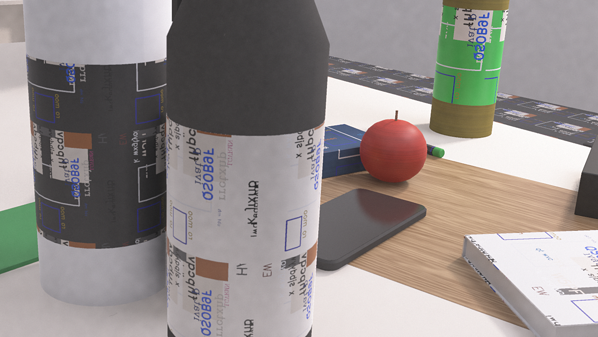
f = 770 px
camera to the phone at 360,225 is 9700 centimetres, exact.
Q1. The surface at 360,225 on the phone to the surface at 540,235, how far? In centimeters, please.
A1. 13.9 centimetres

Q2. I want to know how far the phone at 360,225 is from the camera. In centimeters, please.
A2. About 61.5 centimetres, going by the photo. Is 9700 centimetres a typo?

